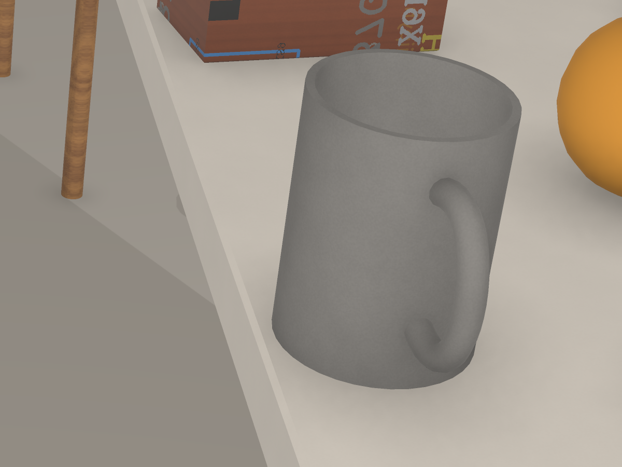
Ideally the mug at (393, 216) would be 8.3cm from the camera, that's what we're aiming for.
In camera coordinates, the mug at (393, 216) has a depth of 61.5cm.
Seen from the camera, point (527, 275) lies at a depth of 72.8cm.
